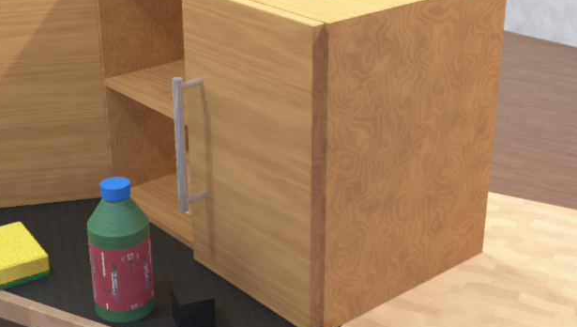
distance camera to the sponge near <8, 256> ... 105.9 cm
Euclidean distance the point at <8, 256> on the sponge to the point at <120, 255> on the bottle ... 17.9 cm
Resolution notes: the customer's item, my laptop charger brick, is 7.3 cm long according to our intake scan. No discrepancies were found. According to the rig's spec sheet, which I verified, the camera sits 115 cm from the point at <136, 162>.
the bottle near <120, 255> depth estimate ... 87.5 cm
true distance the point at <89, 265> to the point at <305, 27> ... 39.5 cm
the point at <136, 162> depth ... 115 cm
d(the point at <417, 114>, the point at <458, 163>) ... 9.8 cm
